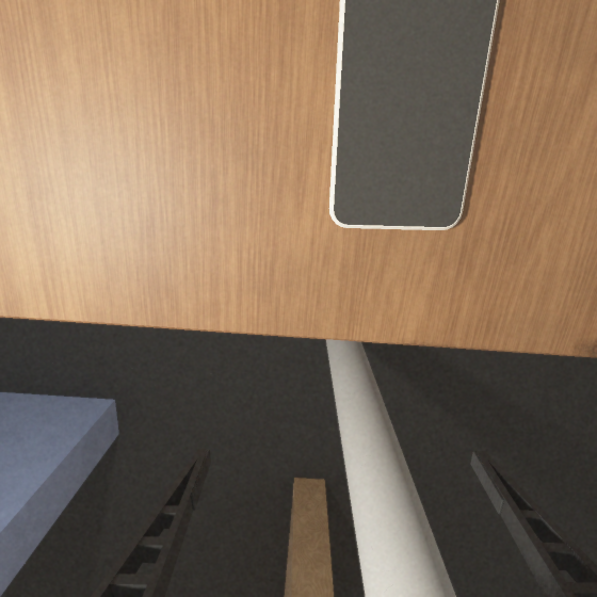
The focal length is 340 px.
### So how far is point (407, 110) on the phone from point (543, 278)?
around 131 mm

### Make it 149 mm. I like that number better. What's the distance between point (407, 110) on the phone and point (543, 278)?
around 131 mm

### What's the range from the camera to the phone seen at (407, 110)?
around 173 mm

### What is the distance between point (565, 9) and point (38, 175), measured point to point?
around 285 mm

